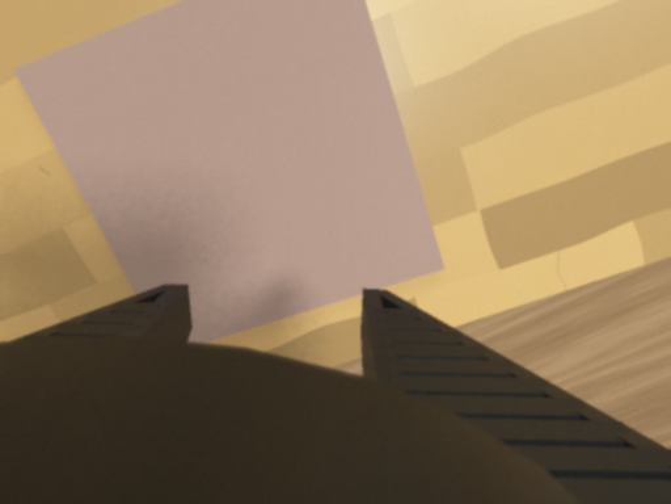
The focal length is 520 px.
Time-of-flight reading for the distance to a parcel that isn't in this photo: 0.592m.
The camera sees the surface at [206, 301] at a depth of 0.184m.
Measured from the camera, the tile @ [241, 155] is 0.165m away.
